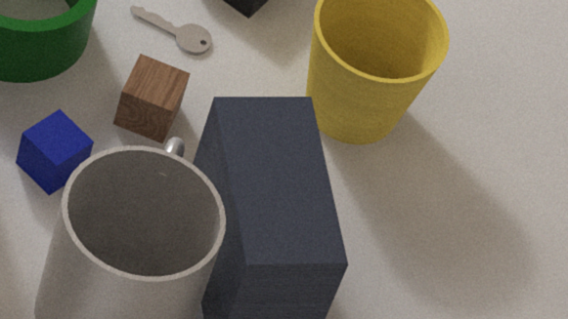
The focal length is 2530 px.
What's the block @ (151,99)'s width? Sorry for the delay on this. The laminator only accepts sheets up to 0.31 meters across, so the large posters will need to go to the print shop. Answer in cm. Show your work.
Distance ≈ 146.9 cm
Edge pixels: (124, 88), (178, 109)
Span in the image = √((178 − 124)² + (109 − 88)²) = 58 px
Real span = distance × span in the image / focal length = 146.9 × 58 / 2530 = 3.4 cm
